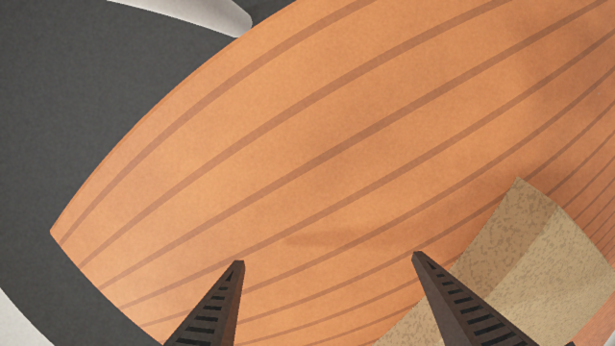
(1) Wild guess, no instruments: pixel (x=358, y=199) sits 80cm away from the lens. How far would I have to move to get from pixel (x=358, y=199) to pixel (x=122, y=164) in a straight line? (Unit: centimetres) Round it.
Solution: about 9cm
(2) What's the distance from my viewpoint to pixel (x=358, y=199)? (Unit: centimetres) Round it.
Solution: about 10cm
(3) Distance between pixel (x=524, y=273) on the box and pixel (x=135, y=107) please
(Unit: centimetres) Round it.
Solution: about 108cm
